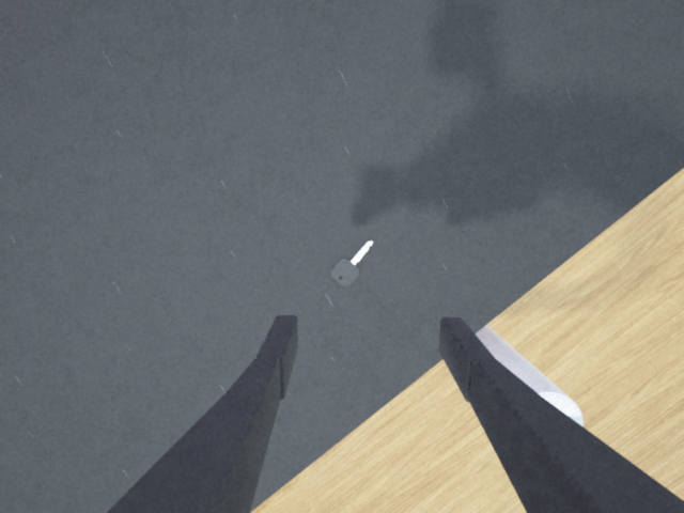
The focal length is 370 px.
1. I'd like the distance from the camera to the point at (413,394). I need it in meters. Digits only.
1.292
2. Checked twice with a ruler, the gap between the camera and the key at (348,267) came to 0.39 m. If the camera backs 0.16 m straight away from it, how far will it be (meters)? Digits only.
0.55
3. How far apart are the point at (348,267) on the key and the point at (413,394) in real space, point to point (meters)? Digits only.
1.028
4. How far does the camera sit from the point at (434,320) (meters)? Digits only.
0.406
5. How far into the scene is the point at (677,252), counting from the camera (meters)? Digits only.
1.202
